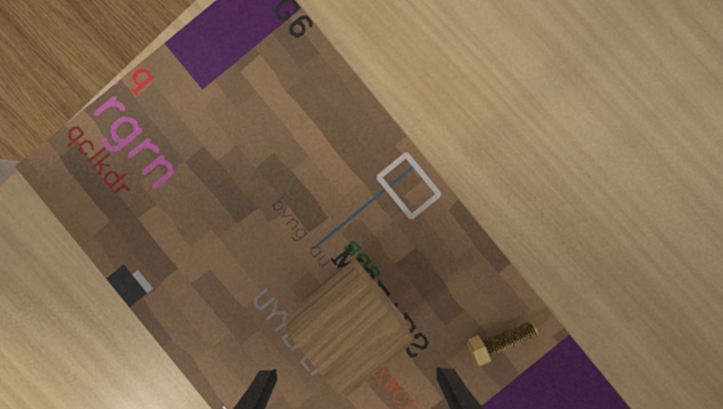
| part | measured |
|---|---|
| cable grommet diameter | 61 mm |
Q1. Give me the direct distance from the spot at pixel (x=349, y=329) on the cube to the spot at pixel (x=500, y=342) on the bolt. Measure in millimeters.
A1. About 99 mm, straight-line.

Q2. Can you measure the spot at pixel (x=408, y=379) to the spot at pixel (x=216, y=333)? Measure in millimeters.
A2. They're about 125 mm apart.

